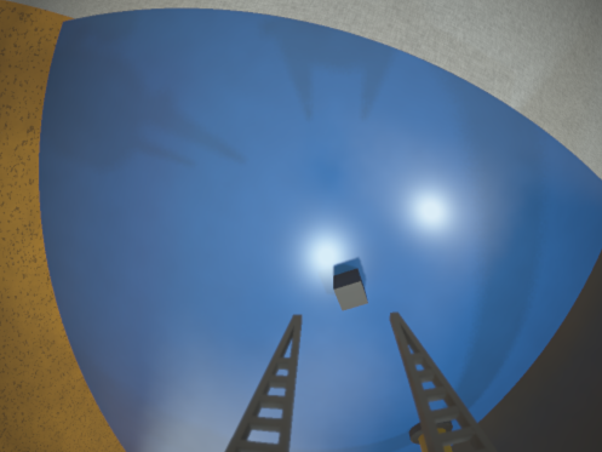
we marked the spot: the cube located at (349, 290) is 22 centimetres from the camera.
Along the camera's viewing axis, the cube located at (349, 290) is 22 centimetres out.
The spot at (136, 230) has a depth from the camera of 25 centimetres.
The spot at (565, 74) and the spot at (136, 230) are 133 centimetres apart.
